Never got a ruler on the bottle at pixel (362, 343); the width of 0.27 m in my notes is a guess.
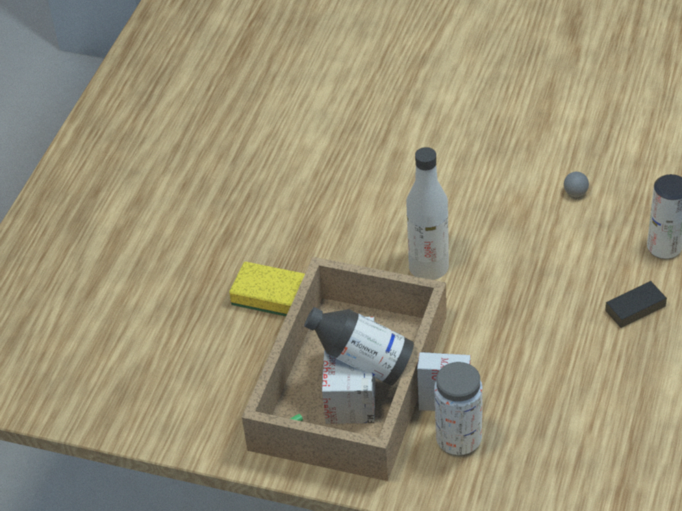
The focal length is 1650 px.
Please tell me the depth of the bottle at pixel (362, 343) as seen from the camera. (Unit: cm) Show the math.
Actual size ≈ 6.6 cm
Opposite edges: (346, 362), (368, 318)
Apparent size = √((368 − 346)² + (362 − 318)²) = 49 px
Distance = focal length × actual size / apparent size = 1650 × 6.6 / 49 = 222.2 cm
